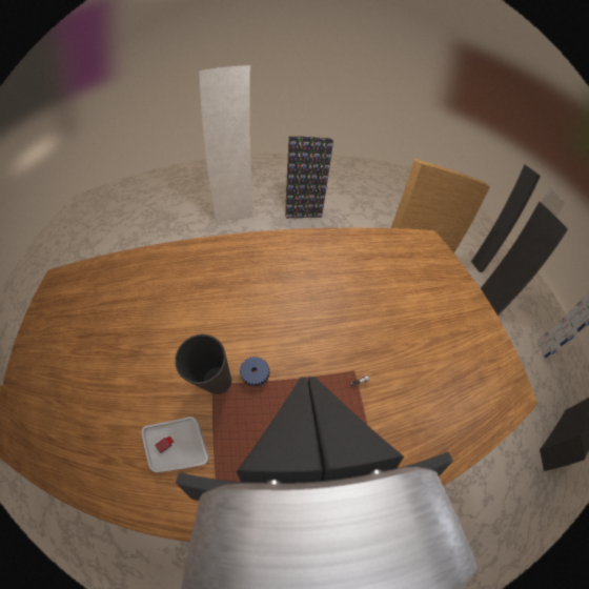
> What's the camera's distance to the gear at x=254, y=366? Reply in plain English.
In camera coordinates, the gear at x=254, y=366 has a depth of 398 millimetres.
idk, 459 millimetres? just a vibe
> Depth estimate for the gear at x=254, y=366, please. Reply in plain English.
Along the camera's viewing axis, the gear at x=254, y=366 is 398 millimetres out.
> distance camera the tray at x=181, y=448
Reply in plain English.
Measured from the camera, the tray at x=181, y=448 is 298 millimetres away.
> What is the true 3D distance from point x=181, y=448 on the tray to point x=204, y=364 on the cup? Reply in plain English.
The Euclidean distance from point x=181, y=448 on the tray to point x=204, y=364 on the cup measures 170 millimetres.
